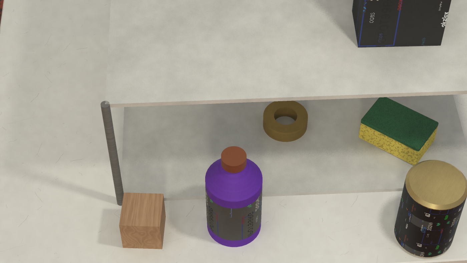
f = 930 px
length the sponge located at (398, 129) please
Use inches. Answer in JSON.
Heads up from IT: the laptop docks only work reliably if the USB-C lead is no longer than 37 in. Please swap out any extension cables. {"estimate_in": 3.7}
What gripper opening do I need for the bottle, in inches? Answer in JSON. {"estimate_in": 2.7}
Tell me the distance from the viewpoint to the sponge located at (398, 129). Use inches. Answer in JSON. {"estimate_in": 48.5}
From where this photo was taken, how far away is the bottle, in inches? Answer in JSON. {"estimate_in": 42.9}
